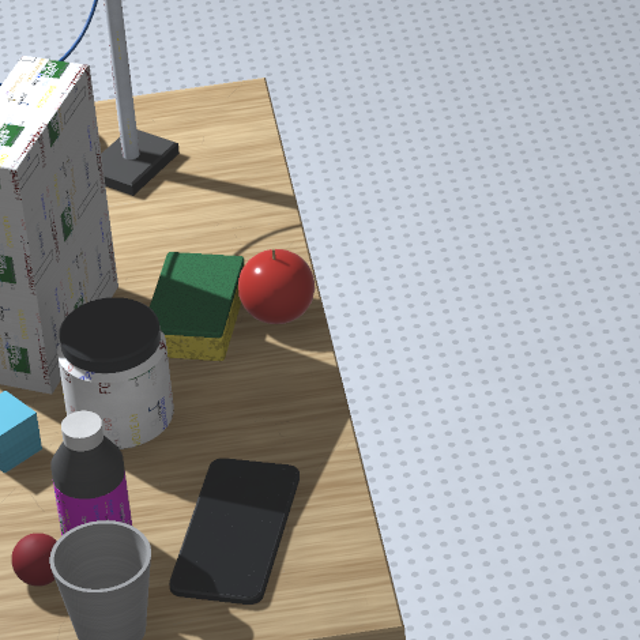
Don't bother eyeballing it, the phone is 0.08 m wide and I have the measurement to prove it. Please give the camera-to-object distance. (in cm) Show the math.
Real span = 8.0 cm (given)
Opposite edges: (192, 517), (278, 544)
Apparent span = √((278 - 192)² + (544 - 517)²) = 90 px
Focal length ≈ 2720 px
Distance from the camera = focal length · real span / apparent span = 2720 · 8.0 / 90 = 241.8 cm
